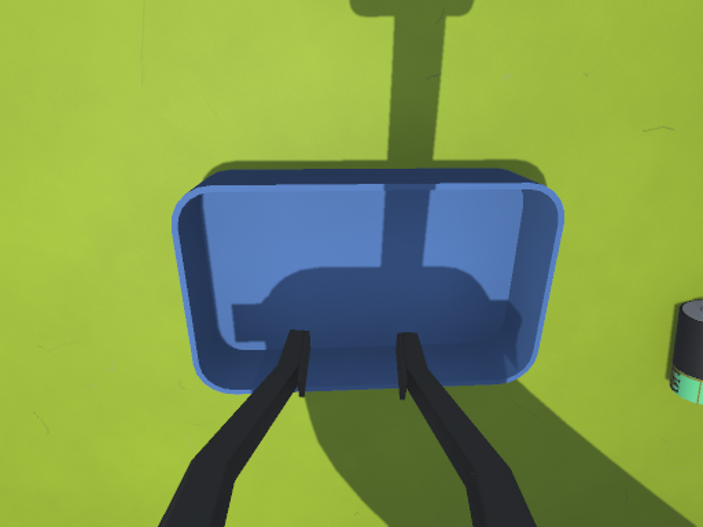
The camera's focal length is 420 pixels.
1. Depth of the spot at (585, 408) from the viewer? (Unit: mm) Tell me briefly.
About 252 millimeters from the camera.
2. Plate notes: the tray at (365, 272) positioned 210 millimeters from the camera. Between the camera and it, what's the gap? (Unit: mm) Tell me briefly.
Depth: 210 millimeters.
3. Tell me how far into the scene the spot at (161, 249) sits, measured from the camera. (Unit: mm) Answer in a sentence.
It's 202 millimeters away.
